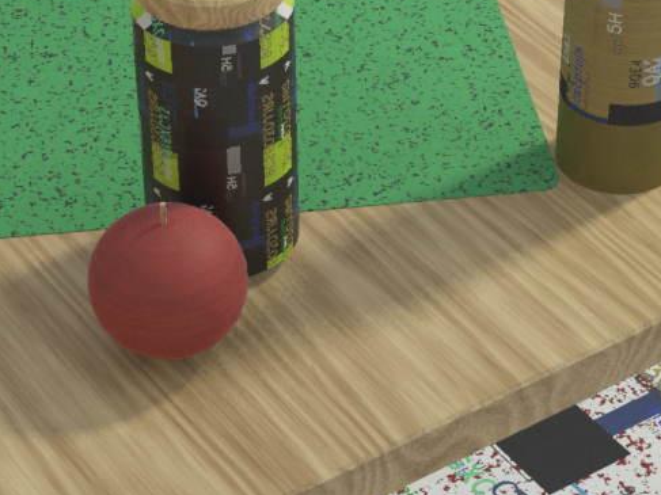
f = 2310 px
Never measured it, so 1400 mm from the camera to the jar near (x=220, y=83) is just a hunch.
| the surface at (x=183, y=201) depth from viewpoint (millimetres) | 1017 |
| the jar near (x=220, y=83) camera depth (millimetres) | 974 |
